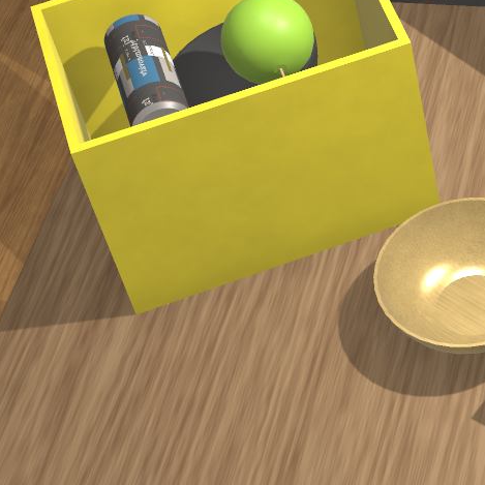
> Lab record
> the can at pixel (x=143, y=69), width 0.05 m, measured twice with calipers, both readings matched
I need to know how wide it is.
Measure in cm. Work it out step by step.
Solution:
Actual size ≈ 5.0 cm (from the question)
There's nothing to calculate: the width is 5.0 cm.
